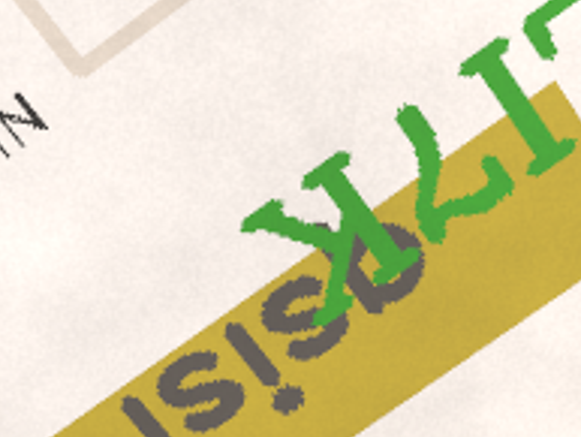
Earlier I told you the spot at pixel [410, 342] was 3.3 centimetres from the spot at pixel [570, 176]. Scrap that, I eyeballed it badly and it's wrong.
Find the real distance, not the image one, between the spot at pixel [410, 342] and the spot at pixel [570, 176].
3.6 centimetres
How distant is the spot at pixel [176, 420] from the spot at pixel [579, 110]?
8 centimetres
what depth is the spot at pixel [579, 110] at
25.1 centimetres
